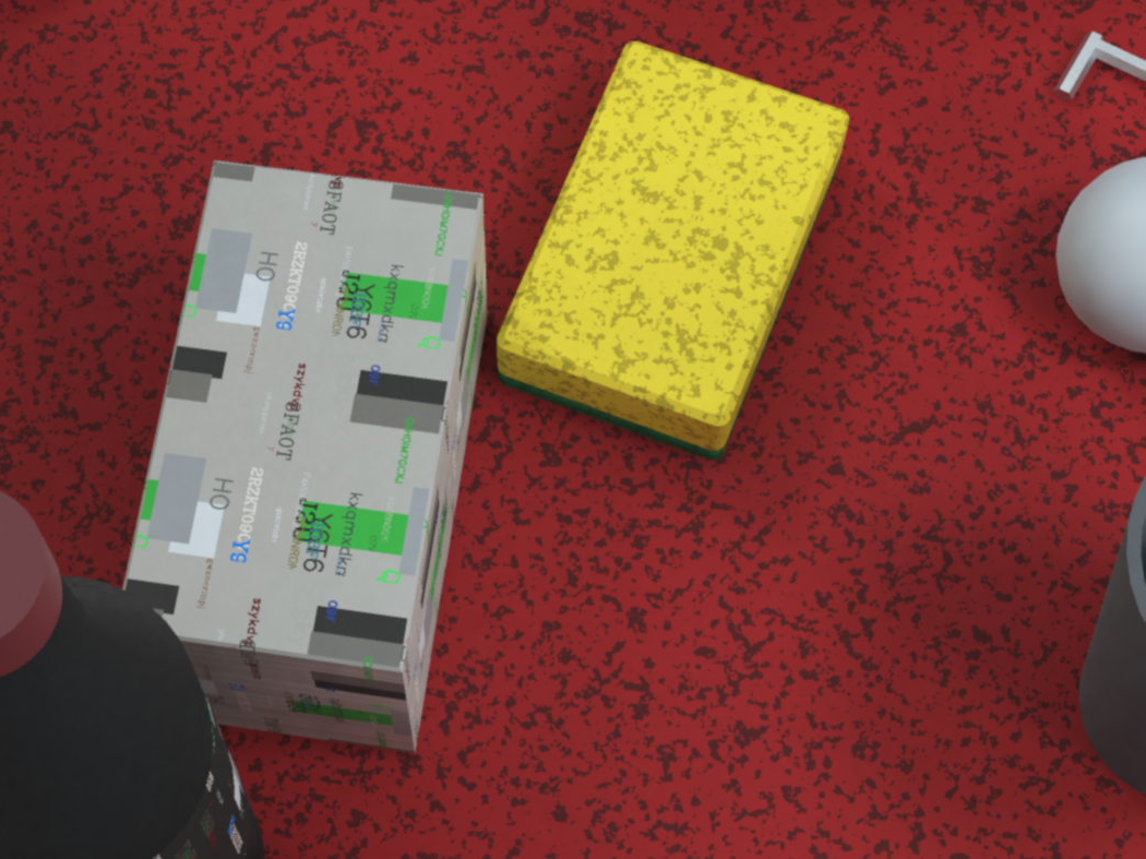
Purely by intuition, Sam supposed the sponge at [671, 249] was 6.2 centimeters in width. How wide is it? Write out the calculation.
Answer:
Depth ≈ 66.9 cm
Edges: (557, 201), (786, 292)
Apparent span = √((786 − 557)² + (292 − 201)²) = 246 px
Focal length ≈ 2550 px
Physical span = depth × apparent span / focal length = 66.9 × 246 / 2550 = 6.5 cm
